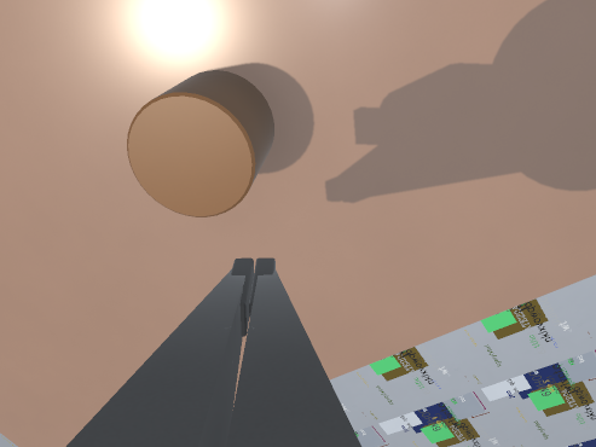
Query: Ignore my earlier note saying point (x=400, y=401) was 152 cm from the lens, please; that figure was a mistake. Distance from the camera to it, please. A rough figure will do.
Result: Approximately 124 cm.
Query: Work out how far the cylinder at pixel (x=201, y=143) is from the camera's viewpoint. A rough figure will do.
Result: Approximately 16 cm.
